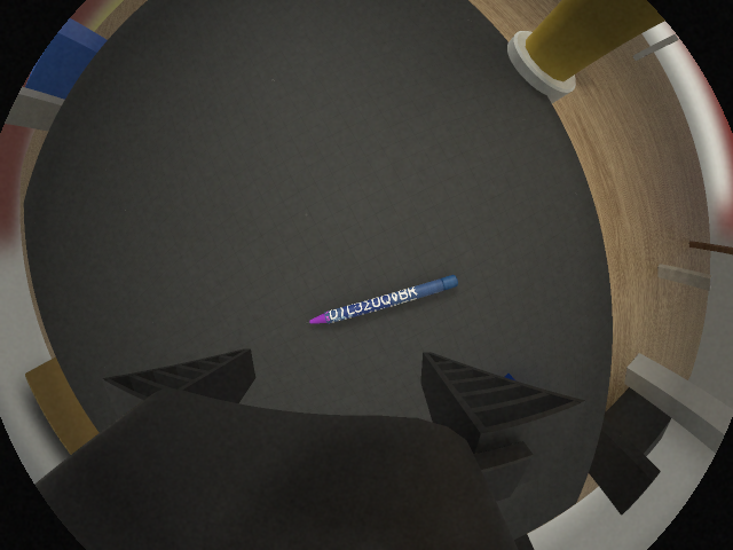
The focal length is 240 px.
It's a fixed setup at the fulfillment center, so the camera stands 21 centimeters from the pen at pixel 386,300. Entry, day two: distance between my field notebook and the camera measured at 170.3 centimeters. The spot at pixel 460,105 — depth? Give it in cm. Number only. 18.9
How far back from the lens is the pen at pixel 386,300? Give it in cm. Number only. 21
